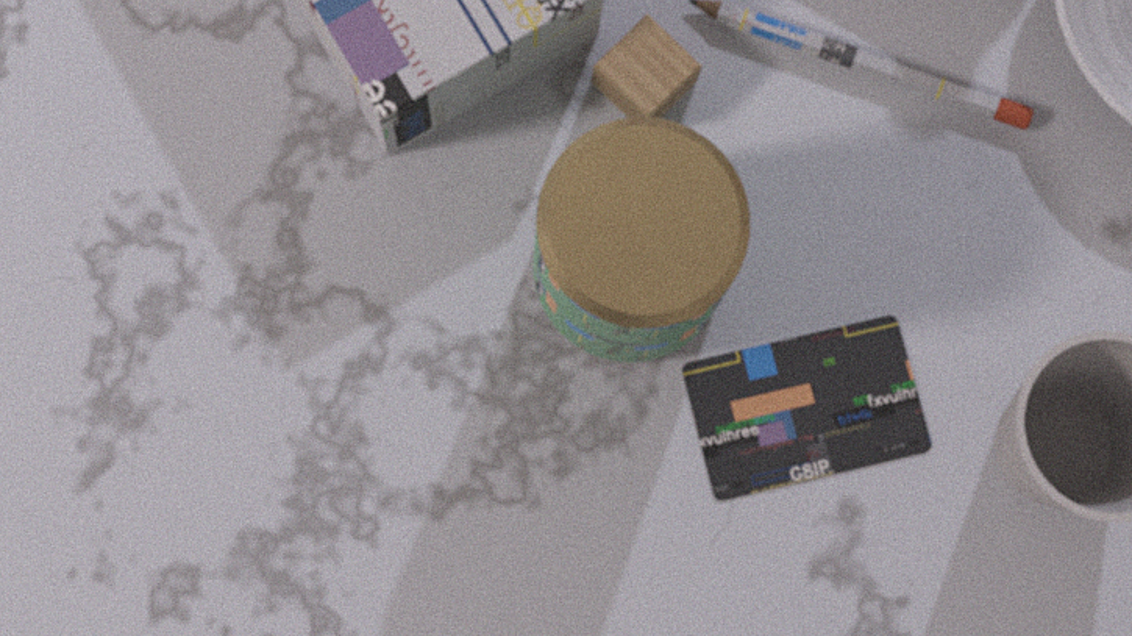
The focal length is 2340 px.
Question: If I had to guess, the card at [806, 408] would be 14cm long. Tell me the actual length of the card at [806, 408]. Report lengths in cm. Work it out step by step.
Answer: Distance ≈ 89.6 cm
Edge pixels: (698, 433), (914, 382)
Span in the image = √((914 − 698)² + (433 − 382)²) = 222 px
Actual span = distance × span in the image / focal length = 89.6 × 222 / 2340 = 8.5 cm
